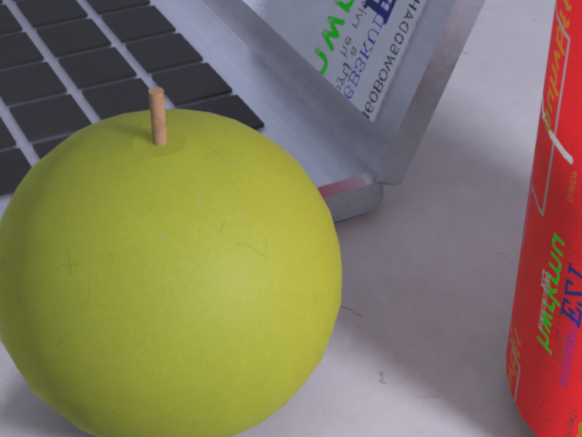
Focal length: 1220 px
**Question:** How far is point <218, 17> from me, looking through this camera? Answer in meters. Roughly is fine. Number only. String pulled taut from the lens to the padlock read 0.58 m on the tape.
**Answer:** 0.35

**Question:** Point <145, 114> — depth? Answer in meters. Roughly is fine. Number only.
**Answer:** 0.22

